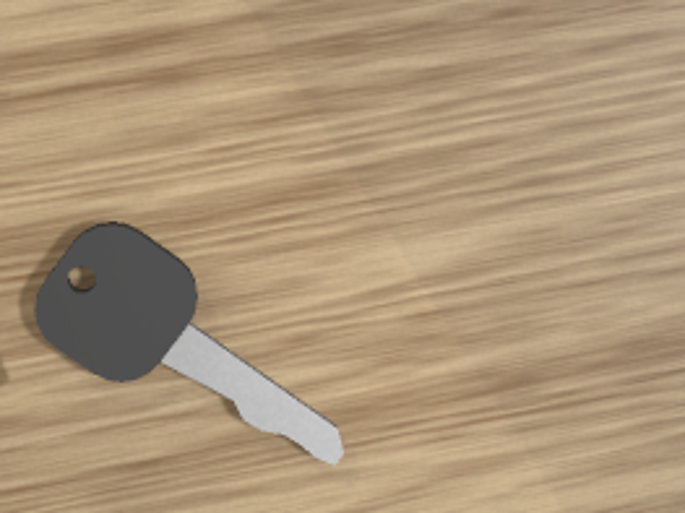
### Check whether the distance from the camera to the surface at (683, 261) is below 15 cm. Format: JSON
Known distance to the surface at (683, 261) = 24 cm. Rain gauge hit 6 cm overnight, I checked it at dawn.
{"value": false}

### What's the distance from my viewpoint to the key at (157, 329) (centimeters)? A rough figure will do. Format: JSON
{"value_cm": 23}

